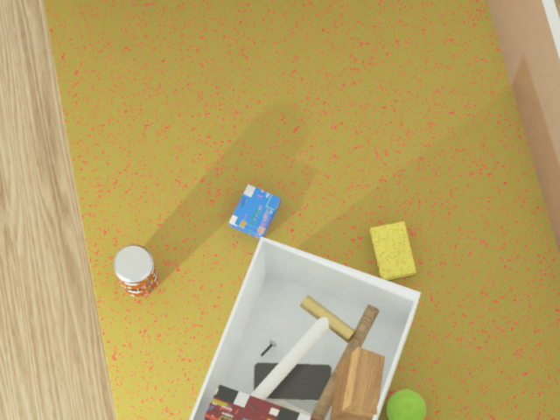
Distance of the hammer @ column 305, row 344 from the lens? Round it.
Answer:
8 feet
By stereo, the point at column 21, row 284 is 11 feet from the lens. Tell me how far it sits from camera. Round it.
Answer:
11 feet
